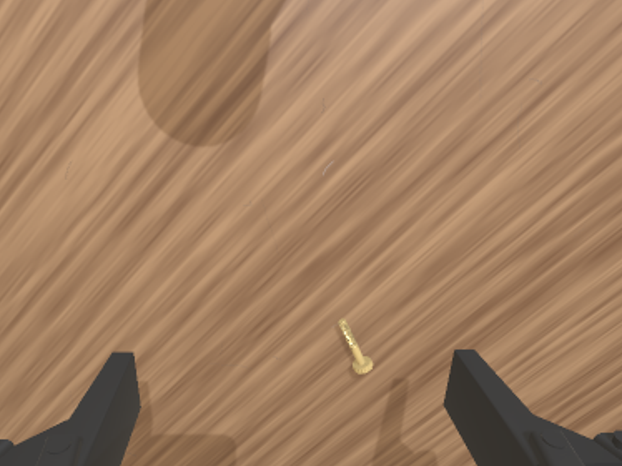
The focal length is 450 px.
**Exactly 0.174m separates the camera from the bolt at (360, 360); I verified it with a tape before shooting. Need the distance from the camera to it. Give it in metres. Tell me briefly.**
Based on your figure, 0.174m.

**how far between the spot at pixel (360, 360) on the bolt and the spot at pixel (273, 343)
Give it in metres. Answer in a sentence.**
I get 0.034m.

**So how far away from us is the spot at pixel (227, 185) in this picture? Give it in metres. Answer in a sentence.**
It's 0.152m away.

